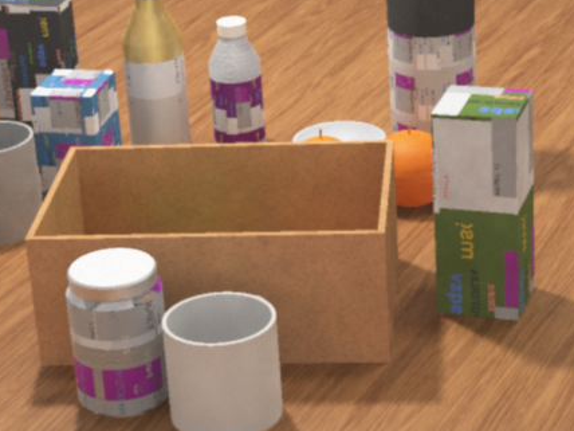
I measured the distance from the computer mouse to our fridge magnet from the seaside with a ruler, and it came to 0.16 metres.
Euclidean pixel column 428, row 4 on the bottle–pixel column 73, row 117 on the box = 0.4 metres
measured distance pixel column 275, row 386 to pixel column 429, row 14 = 0.5 metres
